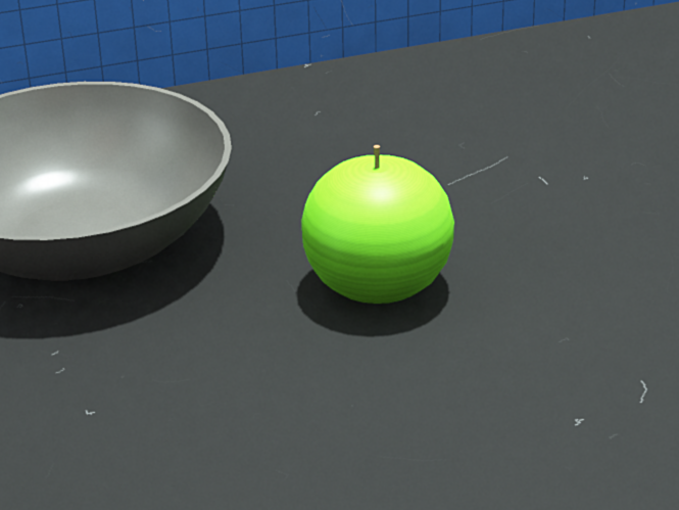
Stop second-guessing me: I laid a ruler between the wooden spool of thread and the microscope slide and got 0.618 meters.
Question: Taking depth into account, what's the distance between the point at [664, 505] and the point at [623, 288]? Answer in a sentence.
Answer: The point at [664, 505] and the point at [623, 288] are 0.145 meters apart.

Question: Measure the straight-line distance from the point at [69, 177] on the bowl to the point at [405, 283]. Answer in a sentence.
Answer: A straight line from the point at [69, 177] on the bowl to the point at [405, 283] would be 0.203 meters long.

